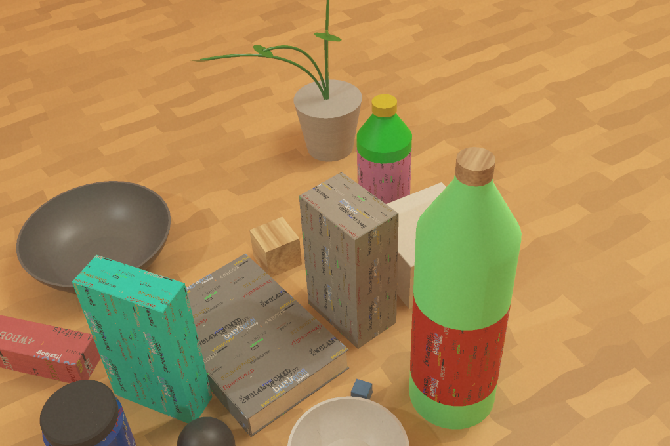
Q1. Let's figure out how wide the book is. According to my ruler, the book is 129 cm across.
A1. I think there's been a mix-up: it looks like 129mm, not 129 cm.

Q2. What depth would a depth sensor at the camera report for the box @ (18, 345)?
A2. 859mm

